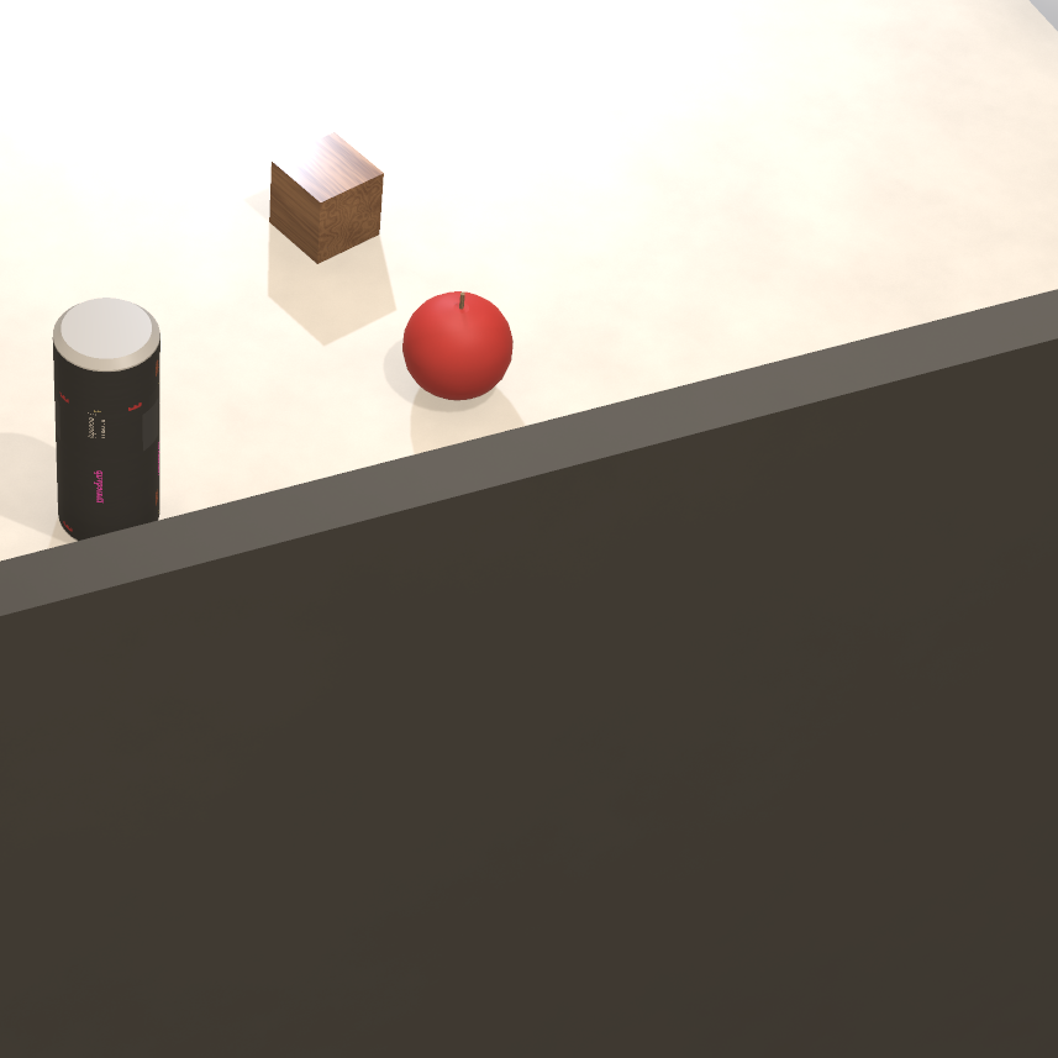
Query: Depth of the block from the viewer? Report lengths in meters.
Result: 1.73 m
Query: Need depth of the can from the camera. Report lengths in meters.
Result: 1.52 m
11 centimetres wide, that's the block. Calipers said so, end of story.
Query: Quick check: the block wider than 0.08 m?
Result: Yes
